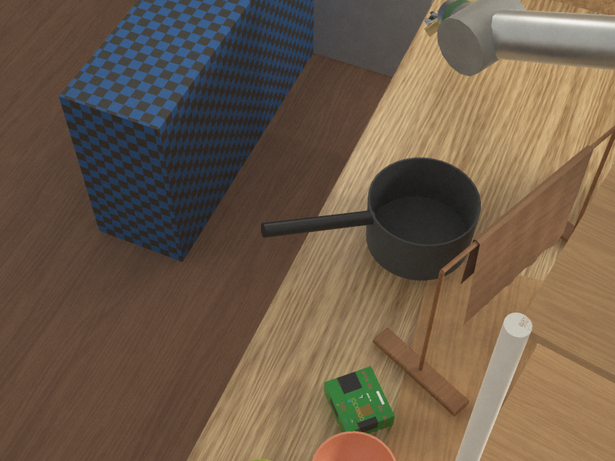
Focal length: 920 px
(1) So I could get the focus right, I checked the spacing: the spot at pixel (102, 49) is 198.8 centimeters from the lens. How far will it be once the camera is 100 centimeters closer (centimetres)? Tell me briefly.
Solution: It works out to 98.8 centimeters.
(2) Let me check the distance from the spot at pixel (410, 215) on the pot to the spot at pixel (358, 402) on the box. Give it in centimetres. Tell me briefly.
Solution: It comes to 35.6 centimeters.
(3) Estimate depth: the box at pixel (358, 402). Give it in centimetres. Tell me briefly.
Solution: The camera is 125.1 centimeters from the box at pixel (358, 402).
